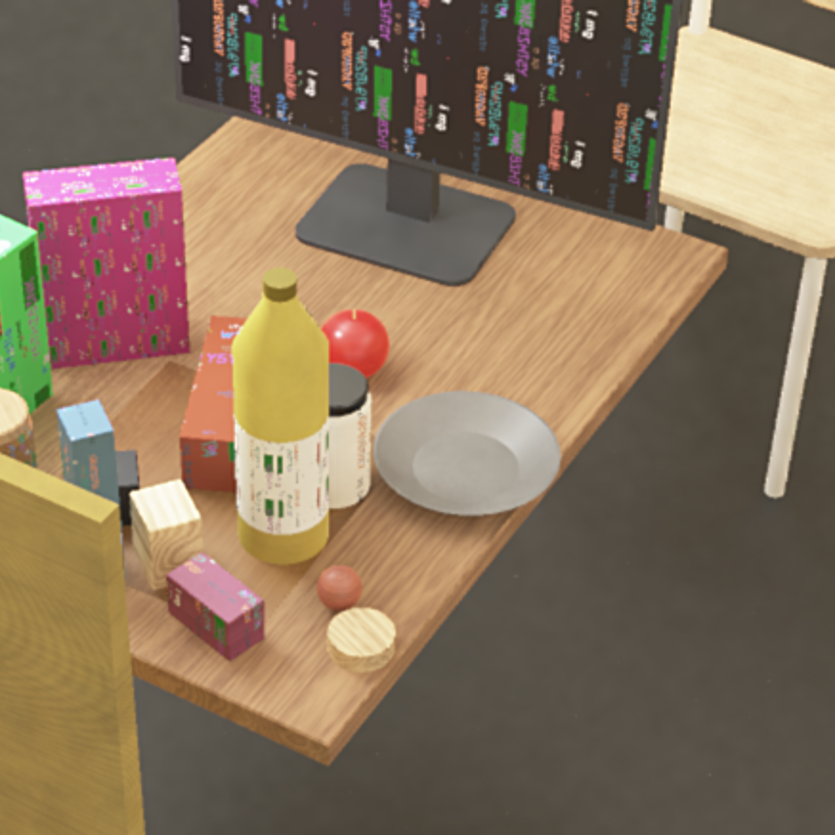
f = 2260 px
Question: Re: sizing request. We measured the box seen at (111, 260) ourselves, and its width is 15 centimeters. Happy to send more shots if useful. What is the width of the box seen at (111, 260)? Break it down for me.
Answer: Physical size = 15.0 cm (as stated)
Answer: 15.0 cm
